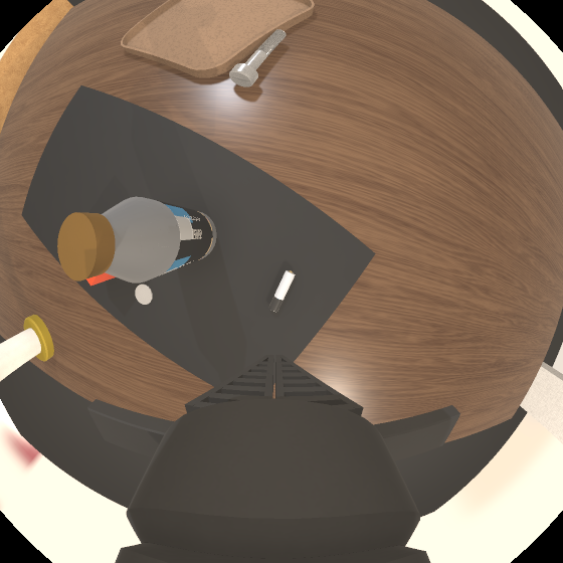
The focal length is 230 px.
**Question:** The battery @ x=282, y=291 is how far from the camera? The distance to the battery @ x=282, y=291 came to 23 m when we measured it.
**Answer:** Roughly 23cm. The 23 m figure must have the wrong number or unit.

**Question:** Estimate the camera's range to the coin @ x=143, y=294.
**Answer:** 23cm

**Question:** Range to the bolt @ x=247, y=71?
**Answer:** 16cm

